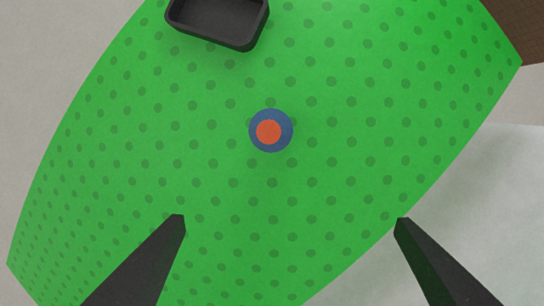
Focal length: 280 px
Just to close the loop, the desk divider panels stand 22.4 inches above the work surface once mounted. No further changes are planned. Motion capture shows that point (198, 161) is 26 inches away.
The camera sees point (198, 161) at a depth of 26 inches.
